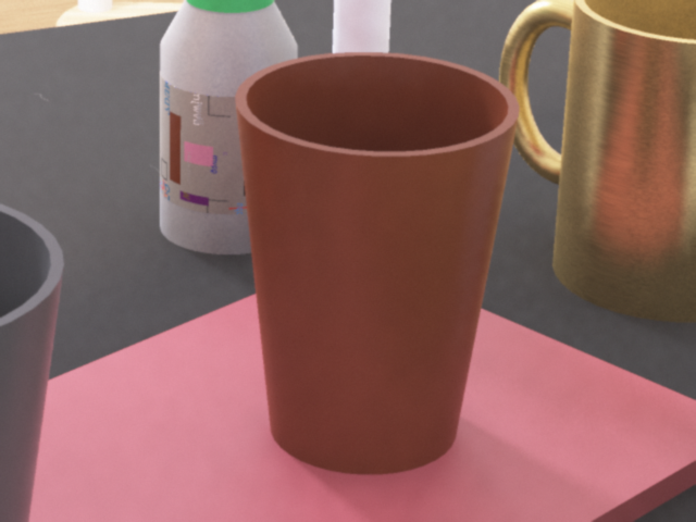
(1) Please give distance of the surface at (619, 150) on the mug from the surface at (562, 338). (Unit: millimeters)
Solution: about 63 mm
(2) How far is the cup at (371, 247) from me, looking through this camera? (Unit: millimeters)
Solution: about 624 mm
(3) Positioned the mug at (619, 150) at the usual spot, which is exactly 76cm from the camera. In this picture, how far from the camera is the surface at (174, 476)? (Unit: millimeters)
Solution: about 659 mm
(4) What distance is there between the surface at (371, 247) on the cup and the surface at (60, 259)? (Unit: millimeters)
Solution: about 101 mm
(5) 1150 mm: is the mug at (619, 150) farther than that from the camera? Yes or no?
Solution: no
